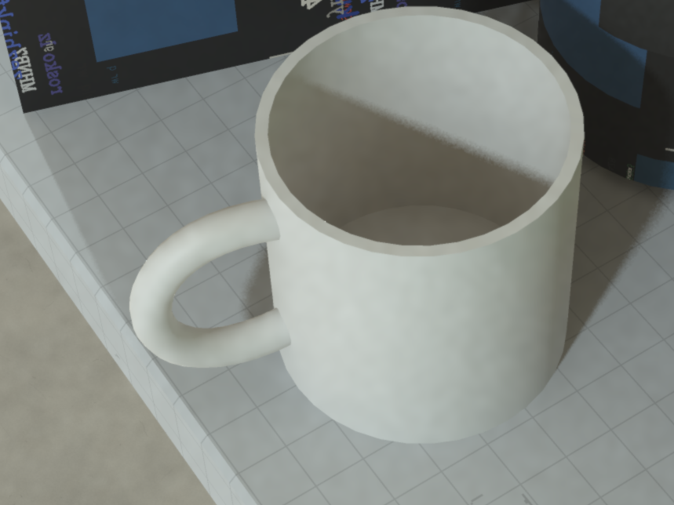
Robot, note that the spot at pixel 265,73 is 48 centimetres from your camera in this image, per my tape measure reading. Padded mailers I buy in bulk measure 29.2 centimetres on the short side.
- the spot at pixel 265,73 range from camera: 48 centimetres
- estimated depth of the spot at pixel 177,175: 46.2 centimetres
